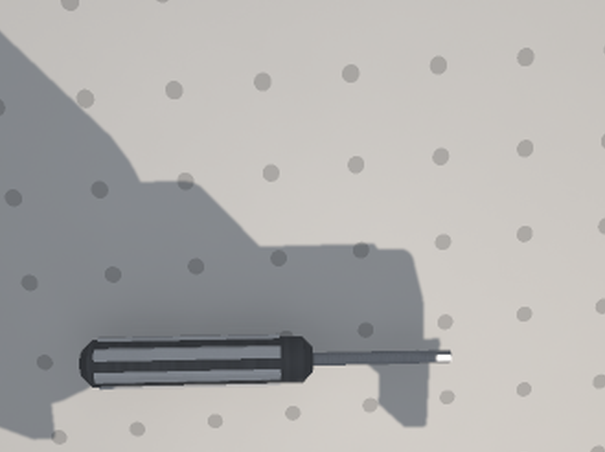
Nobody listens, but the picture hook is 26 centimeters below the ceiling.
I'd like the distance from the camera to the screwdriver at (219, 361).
~17 centimeters
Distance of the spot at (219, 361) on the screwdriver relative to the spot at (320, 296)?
~3.8 centimeters
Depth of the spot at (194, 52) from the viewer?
~17.9 centimeters
